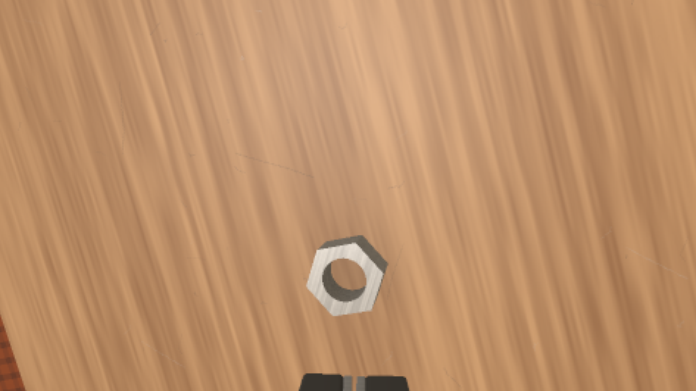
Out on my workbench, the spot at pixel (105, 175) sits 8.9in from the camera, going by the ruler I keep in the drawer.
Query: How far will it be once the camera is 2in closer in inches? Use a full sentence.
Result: That comes to 6.9in.
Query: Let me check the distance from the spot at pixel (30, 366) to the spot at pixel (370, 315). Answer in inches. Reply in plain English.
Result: Straight-line distance, the spot at pixel (30, 366) to the spot at pixel (370, 315): 6.4in.
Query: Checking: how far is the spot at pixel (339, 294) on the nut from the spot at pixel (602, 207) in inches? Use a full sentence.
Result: In the real scene, the spot at pixel (339, 294) on the nut and the spot at pixel (602, 207) are separated by 3.9in, point to point.
